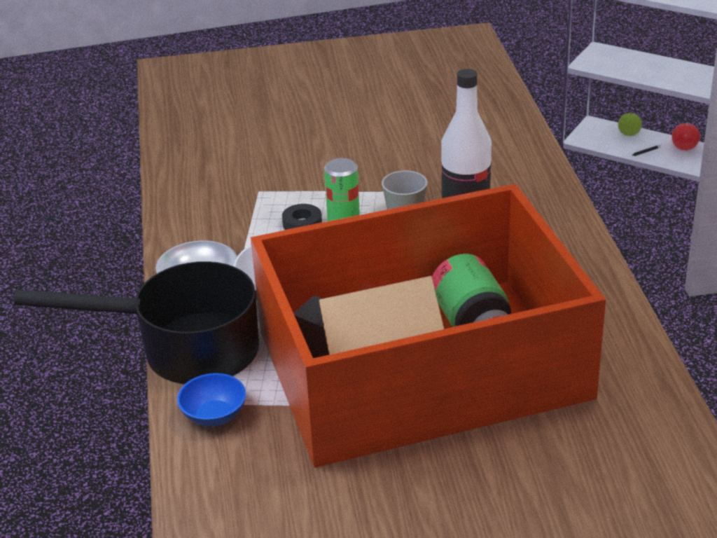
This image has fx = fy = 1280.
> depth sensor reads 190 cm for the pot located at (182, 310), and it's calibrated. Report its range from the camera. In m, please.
1.9
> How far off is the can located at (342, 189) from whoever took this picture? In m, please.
1.99
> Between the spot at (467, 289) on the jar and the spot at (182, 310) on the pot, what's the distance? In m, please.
0.43
